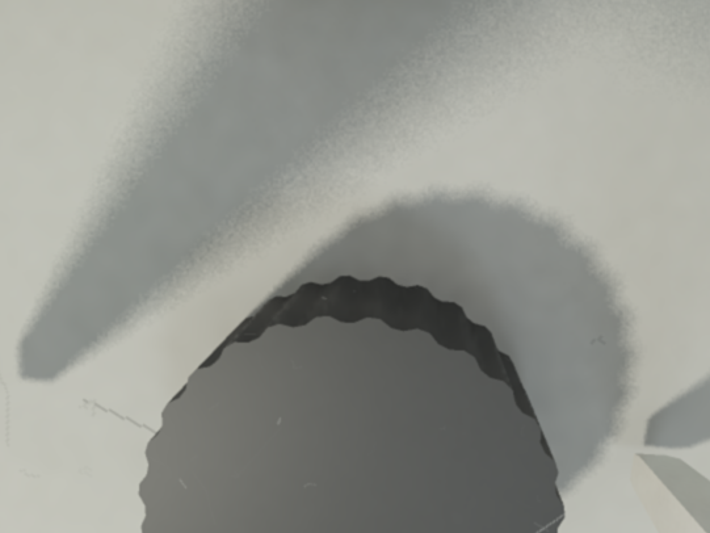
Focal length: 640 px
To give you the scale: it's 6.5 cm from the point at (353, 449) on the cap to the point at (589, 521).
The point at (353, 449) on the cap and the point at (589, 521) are 6.5 cm apart.
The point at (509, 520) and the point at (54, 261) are 10.4 cm apart.
